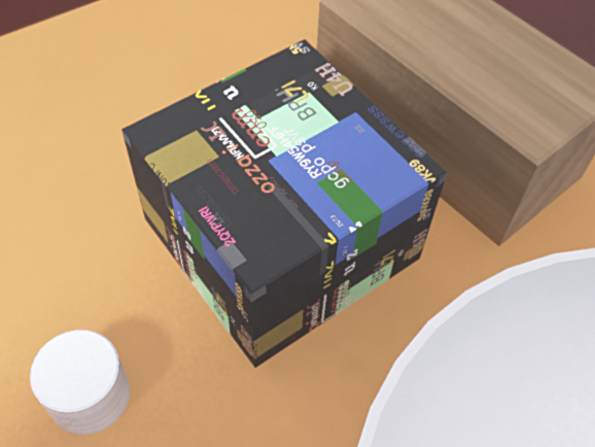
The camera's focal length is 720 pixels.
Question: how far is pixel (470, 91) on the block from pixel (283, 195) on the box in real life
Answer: 8.2 centimeters.

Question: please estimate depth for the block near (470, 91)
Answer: 25.6 centimeters.

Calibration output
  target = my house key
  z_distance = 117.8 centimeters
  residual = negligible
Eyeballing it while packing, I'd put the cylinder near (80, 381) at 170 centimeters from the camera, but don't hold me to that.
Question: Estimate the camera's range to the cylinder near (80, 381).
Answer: 22.3 centimeters.

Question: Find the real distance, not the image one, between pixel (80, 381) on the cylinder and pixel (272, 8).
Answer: 21.2 centimeters.

